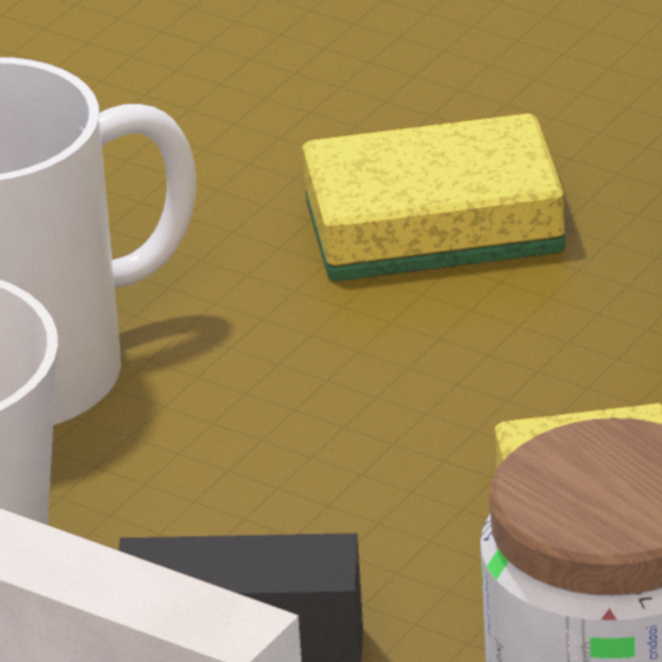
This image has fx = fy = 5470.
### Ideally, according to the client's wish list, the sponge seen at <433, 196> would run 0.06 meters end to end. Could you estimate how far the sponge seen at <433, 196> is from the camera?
1.93 meters

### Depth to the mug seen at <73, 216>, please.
1.82 meters

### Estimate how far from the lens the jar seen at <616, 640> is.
1.6 meters

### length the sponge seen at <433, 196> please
0.09 meters

